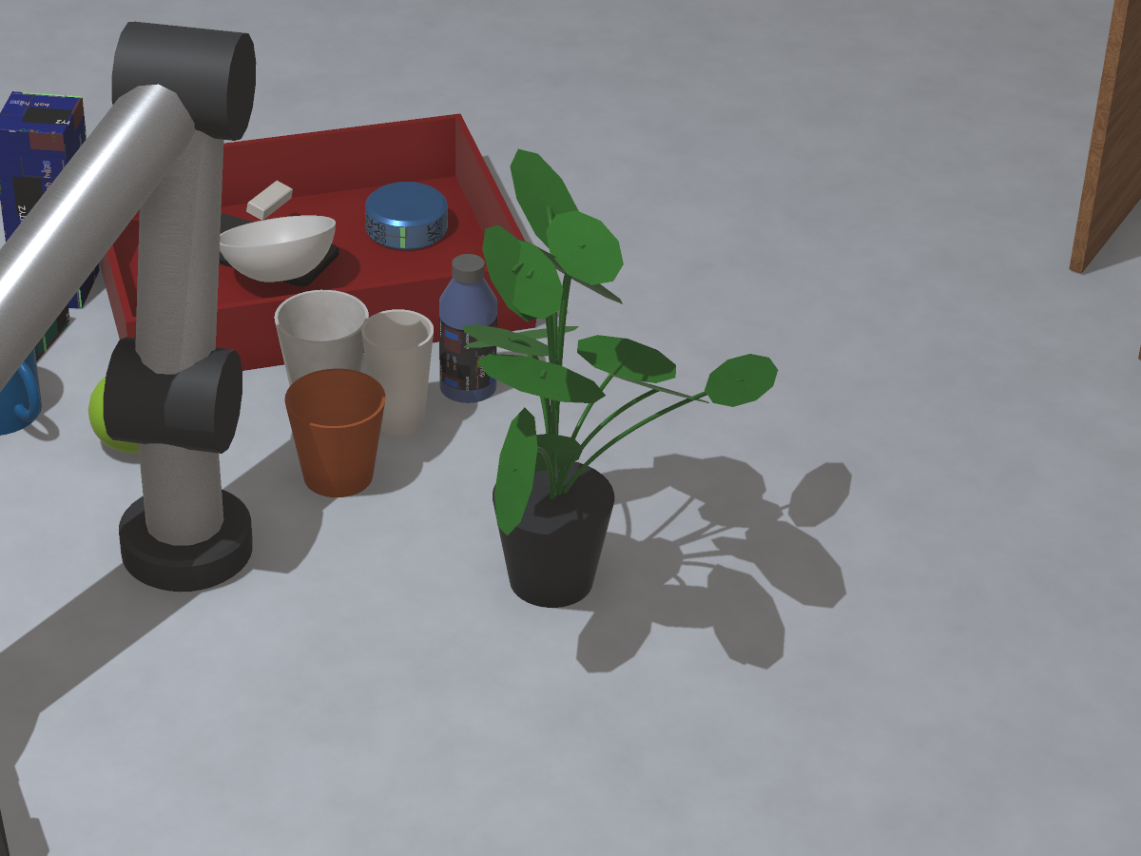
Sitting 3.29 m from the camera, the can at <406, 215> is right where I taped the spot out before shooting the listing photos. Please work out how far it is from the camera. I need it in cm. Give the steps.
Depth ~ 329.0 cm (as stated)
Answer: 329.0 cm
